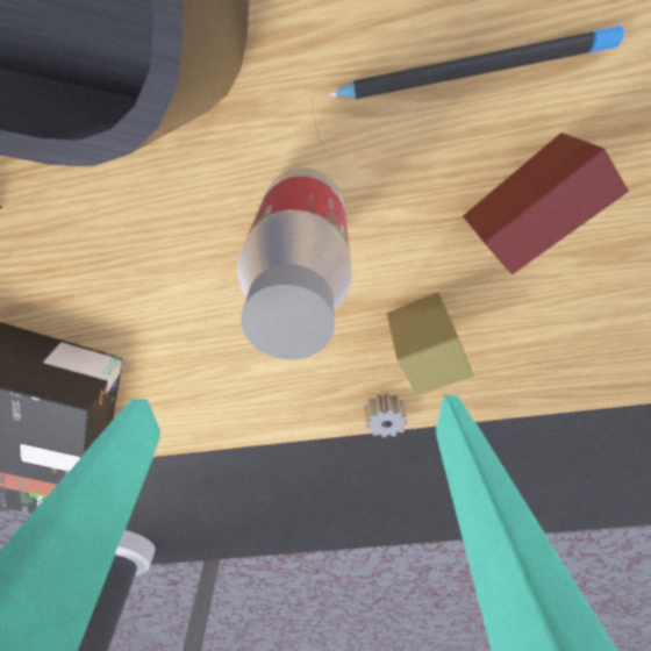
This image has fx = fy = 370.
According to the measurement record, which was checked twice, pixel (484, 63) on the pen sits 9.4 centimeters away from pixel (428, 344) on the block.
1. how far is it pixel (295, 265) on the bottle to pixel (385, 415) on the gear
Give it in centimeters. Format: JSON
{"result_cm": 13.6}
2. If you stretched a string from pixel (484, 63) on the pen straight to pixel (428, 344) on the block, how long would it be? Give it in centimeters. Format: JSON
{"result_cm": 9.4}
